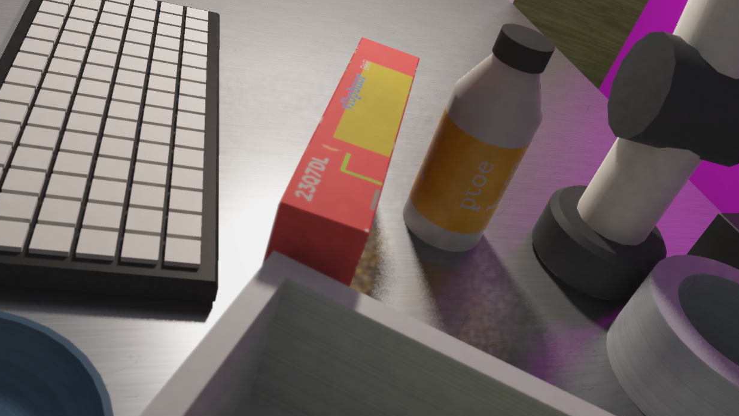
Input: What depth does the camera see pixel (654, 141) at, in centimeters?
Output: Looks like 36.3 cm.
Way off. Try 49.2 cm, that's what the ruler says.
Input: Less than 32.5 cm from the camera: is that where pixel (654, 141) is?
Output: No.
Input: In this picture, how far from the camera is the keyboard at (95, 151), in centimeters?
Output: 49.3 cm from the camera.
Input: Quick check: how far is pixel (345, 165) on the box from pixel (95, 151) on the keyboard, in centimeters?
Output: 21.8 cm
